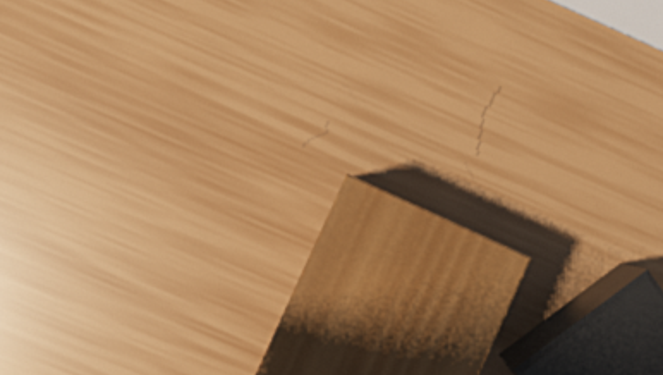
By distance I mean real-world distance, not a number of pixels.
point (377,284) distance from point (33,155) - 3 in.
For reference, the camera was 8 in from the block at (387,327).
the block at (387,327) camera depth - 8 in.
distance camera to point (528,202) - 9 in.
